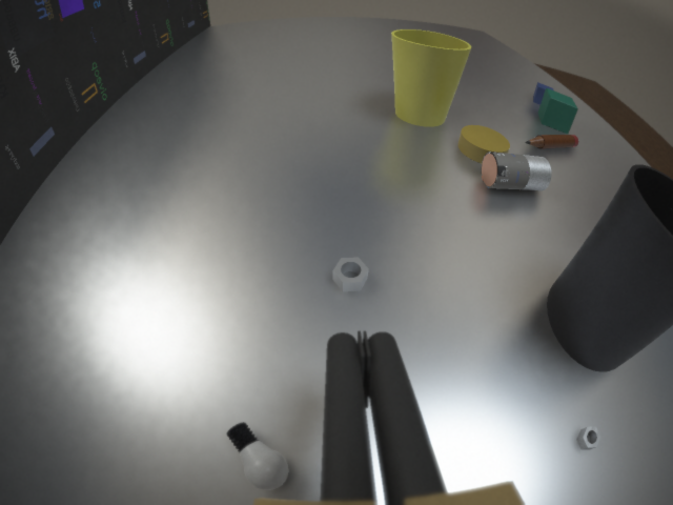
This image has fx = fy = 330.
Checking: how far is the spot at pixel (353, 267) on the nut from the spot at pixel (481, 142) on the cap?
200 mm
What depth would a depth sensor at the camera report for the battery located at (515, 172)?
255 mm
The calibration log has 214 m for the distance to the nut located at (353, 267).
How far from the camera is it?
I think there's been a mix-up: it looks like 214 mm, not 214 m.
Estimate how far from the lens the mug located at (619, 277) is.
128 mm
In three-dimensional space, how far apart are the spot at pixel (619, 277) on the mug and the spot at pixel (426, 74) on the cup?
260 mm
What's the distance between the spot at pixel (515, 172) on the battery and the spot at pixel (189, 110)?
390 mm
